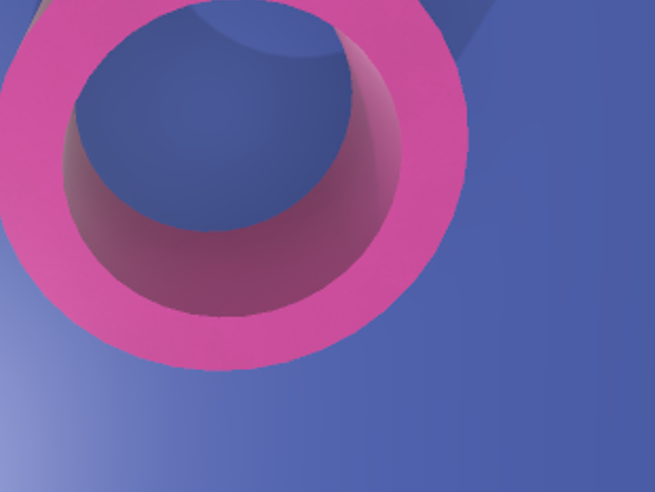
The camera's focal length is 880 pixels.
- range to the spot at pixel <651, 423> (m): 0.318
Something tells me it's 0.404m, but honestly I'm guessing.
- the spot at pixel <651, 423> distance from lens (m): 0.318
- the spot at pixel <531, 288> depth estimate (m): 0.284
